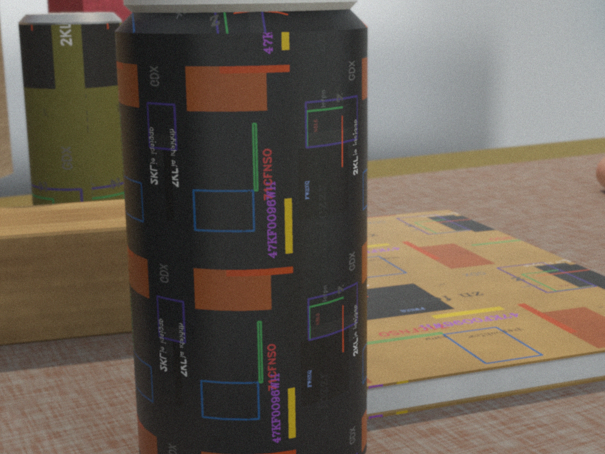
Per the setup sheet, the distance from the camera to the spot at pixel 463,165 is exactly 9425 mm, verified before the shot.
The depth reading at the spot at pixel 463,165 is 9425 mm.
